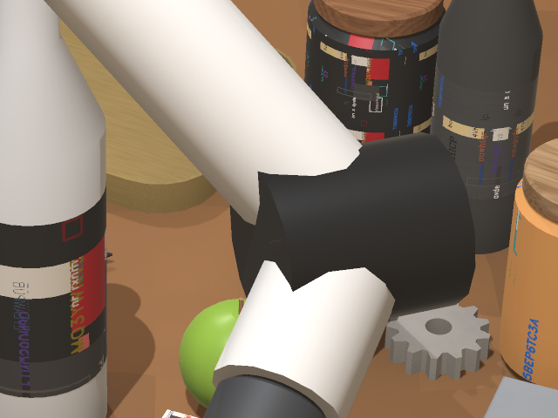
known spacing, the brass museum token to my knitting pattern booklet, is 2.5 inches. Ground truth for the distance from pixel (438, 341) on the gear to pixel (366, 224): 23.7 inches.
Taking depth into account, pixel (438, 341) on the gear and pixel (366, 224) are 23.7 inches apart.
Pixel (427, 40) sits 63.3 inches from the camera.
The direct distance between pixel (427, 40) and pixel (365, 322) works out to 27.4 inches.
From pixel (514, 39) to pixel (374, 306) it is 25.1 inches.
